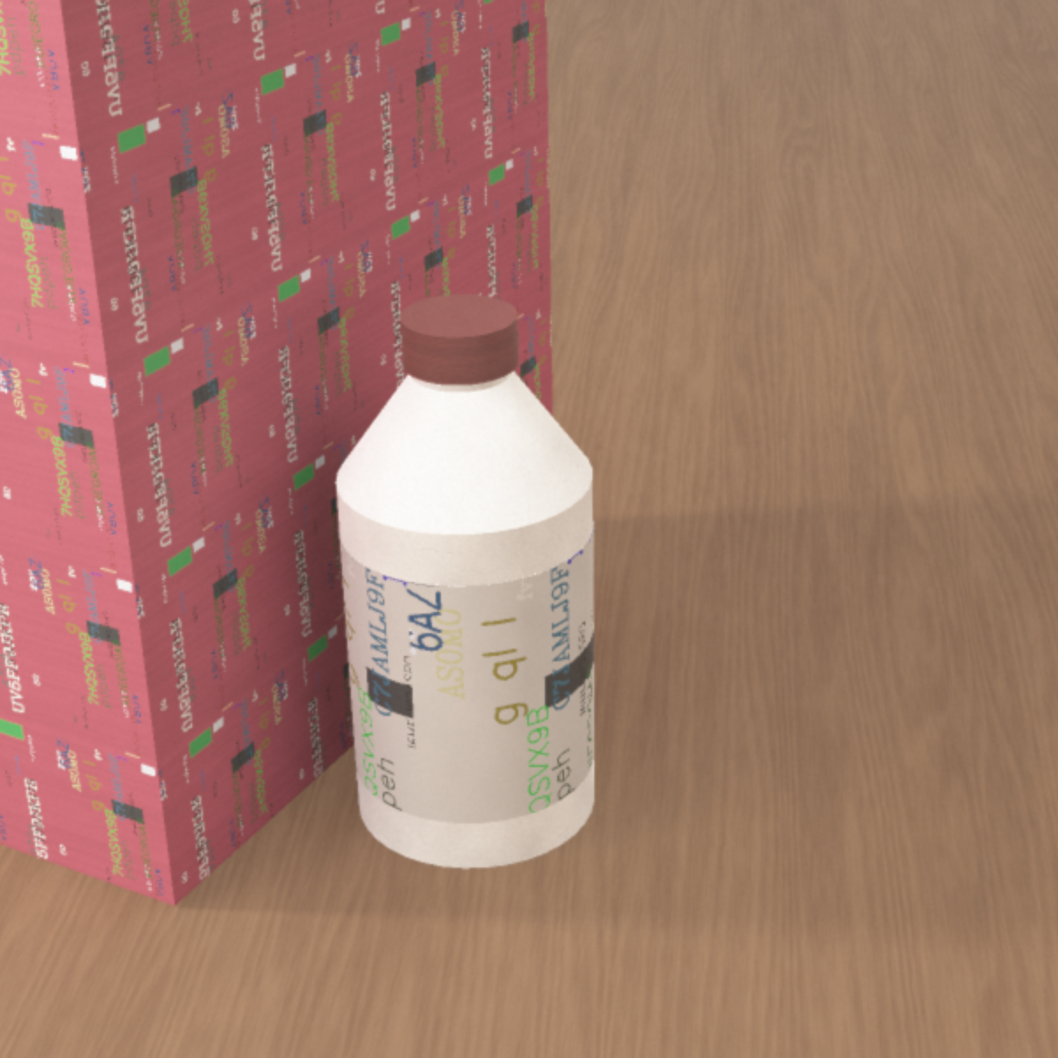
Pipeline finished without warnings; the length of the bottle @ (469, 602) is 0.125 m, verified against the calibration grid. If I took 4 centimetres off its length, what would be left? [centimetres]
8.5 centimetres
